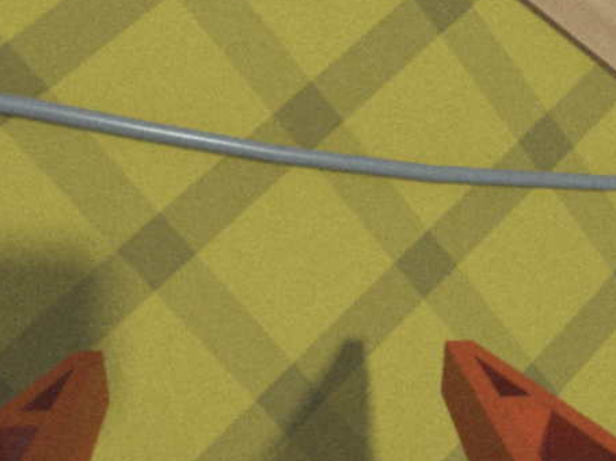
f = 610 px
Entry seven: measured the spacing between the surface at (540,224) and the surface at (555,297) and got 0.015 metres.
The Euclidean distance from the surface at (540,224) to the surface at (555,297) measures 0.015 metres.
